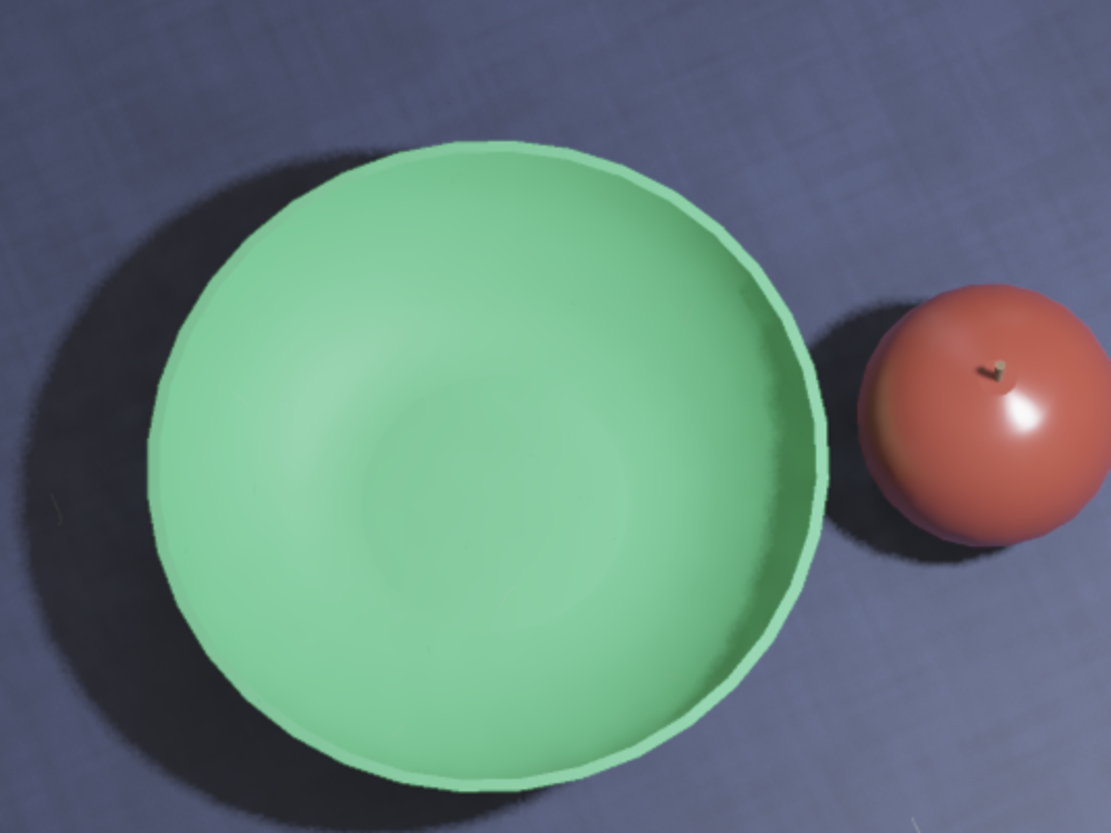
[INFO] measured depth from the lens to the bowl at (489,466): 118.1 centimetres
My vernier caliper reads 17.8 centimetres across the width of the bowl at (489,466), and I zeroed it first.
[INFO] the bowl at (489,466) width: 17.8 centimetres
